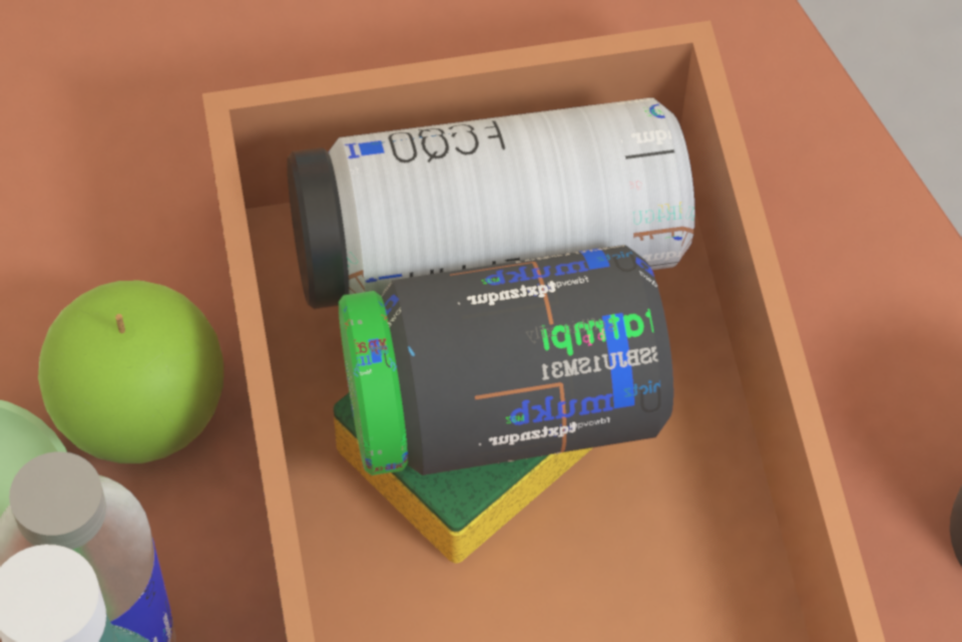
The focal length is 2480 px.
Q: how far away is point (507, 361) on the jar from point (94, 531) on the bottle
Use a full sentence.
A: The distance from point (94, 531) on the bottle to point (507, 361) on the jar is 15.4 cm.
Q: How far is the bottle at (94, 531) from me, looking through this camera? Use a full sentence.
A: The bottle at (94, 531) is at a depth of 81.2 cm.
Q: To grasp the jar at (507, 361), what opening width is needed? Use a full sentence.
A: Measured across, the jar at (507, 361) comes to 7 cm.
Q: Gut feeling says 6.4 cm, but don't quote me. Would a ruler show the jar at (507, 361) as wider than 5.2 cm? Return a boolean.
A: true
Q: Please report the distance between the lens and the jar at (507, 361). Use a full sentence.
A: In camera coordinates, the jar at (507, 361) has a depth of 86.2 cm.
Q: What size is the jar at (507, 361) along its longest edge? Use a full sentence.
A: The overall length of the jar at (507, 361) works out to 11.3 cm.
